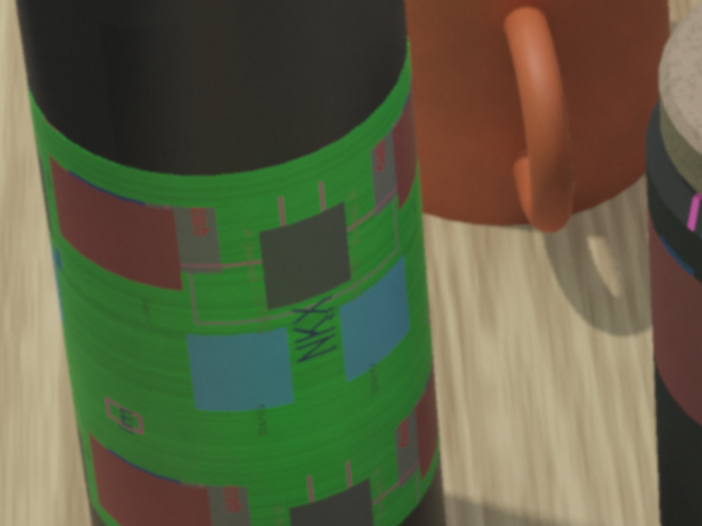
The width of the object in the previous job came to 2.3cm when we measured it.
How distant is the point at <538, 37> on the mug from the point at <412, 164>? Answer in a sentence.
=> My estimate is 12.6cm.
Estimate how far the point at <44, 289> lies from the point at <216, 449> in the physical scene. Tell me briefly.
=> About 16.5cm, straight-line.
